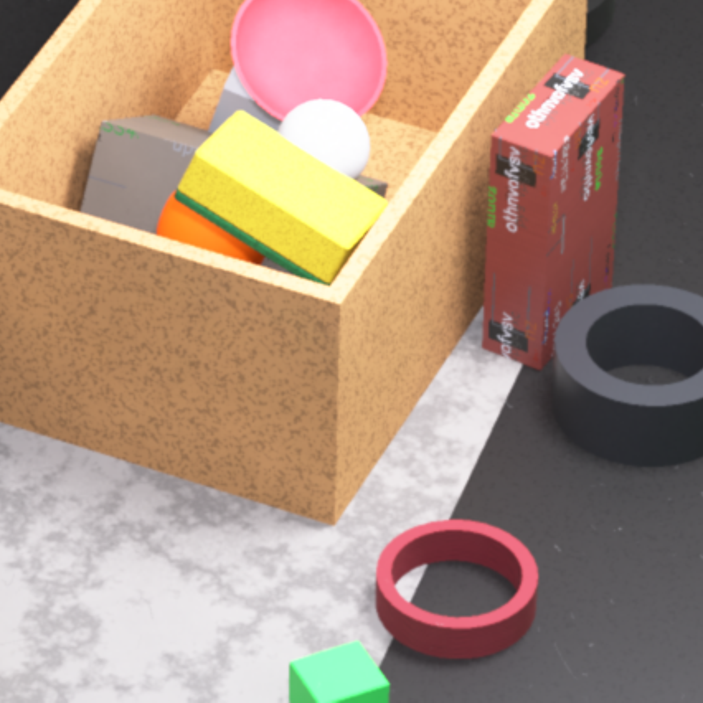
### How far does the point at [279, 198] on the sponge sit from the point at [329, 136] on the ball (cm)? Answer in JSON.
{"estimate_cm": 9}

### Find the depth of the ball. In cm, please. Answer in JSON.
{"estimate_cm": 380}

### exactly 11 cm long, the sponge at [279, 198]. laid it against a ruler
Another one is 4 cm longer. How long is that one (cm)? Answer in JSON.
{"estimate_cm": 15}

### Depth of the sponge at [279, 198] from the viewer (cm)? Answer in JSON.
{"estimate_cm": 375}

